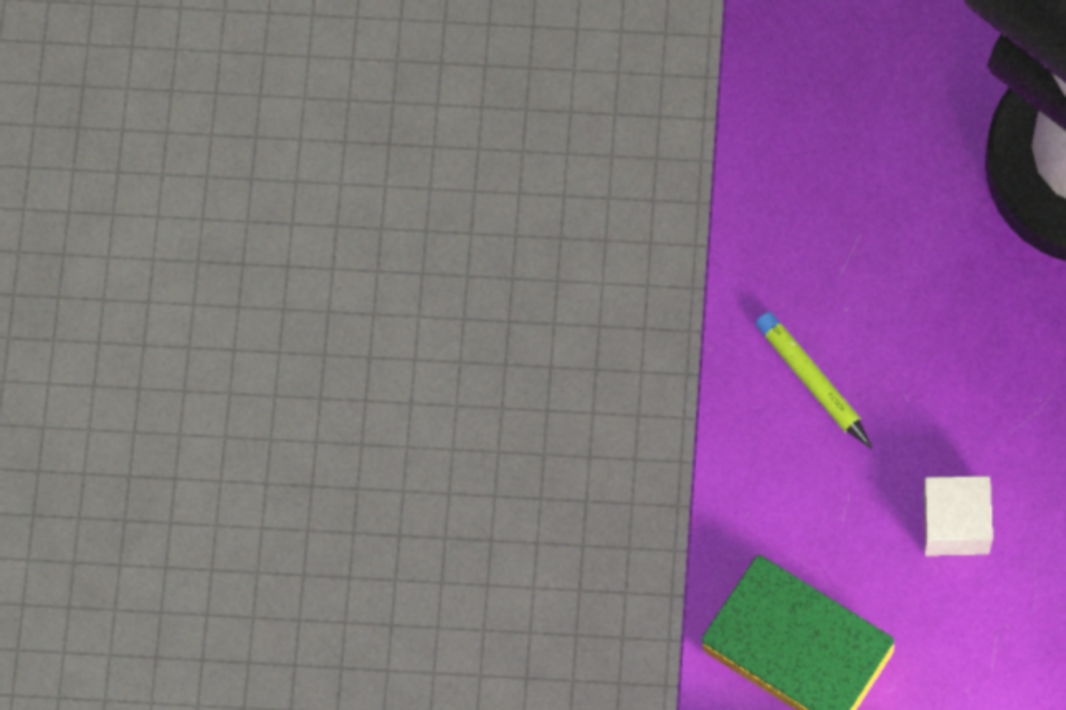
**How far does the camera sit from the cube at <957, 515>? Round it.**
2.1 m, roughly.

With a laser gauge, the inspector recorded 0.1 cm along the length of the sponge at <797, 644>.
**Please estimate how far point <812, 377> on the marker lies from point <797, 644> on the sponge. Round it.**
I'd say 0.2 m.

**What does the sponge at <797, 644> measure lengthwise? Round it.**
I think there's been a mix-up: it looks like 0.1 m, not 0.1 cm.

